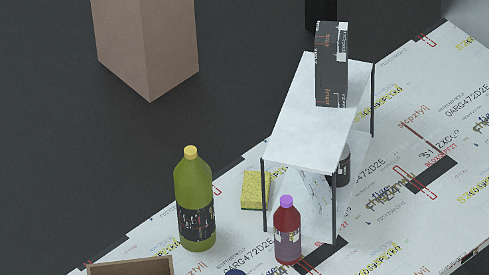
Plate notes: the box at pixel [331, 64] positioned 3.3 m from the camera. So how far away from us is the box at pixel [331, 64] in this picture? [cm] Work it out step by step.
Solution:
Distance from the camera = 330.0 cm, as given
There's nothing to calculate: the depth is 330.0 cm.
